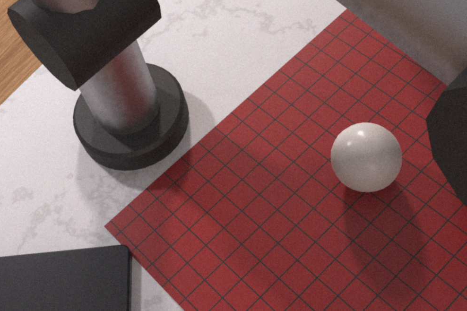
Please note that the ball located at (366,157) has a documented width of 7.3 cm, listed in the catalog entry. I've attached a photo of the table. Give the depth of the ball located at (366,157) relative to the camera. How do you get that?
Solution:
True span = 7.3 cm, as given
Edge pixels: (341, 132), (391, 182)
Apparent span = sqrt((391 - 341)^2 + (182 - 132)^2) = 71 px
Focal length: about 740 px
Depth = focal length * true span / apparent span = 740 * 7.3 / 71 = 76.1 cm
